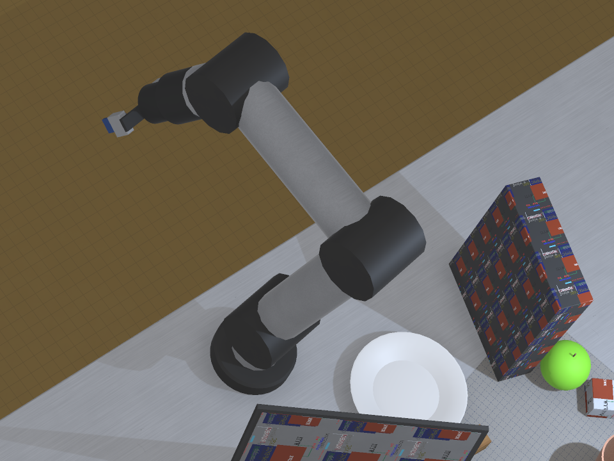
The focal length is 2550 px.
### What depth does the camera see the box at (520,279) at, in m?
about 3.76 m

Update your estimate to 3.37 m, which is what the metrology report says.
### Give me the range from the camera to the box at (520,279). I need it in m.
3.37 m

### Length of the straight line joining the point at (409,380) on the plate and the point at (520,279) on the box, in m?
about 0.22 m

